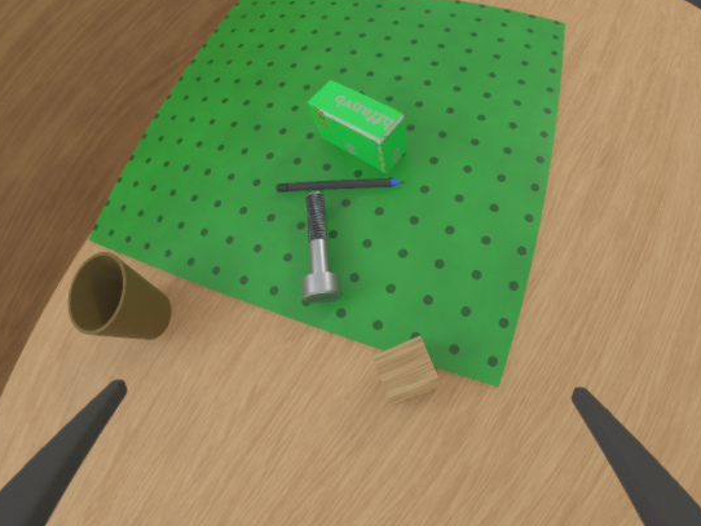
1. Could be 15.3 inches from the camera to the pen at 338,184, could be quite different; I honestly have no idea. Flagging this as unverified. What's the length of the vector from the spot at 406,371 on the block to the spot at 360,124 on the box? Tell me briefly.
approx 7.5 inches
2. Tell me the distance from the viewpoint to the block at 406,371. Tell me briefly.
I'd say 10.3 inches.
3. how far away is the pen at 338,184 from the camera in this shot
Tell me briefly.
About 13.8 inches from the camera.
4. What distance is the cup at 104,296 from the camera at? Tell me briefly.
Looks like 12.7 inches.
